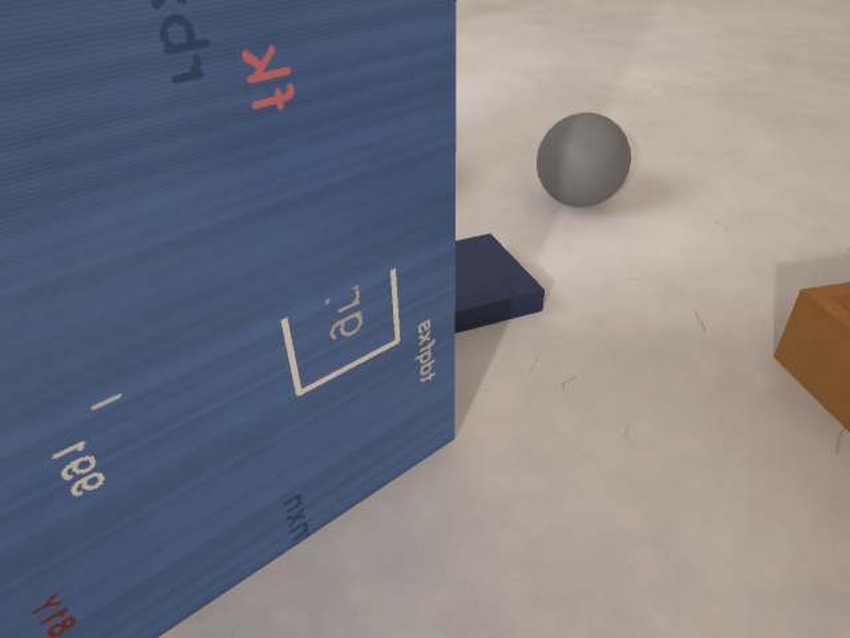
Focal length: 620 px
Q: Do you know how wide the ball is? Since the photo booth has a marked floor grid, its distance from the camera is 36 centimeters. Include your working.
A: Distance ≈ 36.0 cm (as stated)
Edges: (537, 160), (630, 160)
Apparent span = 630 − 537 = 93 px
Physical span = distance × apparent span ÷ focal length = 36.0 × 93 ÷ 620 = 5.4 cm
